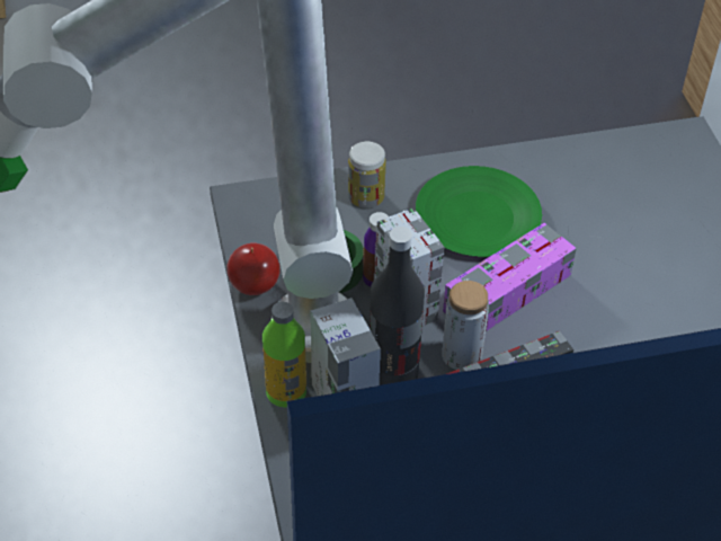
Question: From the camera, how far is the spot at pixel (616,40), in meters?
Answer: 4.01 metres

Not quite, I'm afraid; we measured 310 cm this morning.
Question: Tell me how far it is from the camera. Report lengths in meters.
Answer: 3.1 metres

